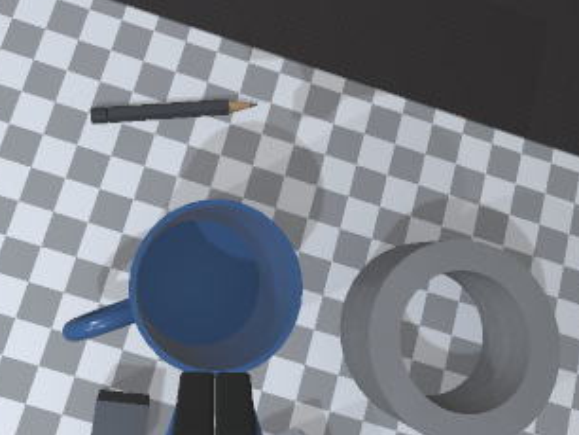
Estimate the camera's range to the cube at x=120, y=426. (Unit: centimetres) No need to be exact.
32
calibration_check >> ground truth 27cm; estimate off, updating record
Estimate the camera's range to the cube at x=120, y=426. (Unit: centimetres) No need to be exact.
27
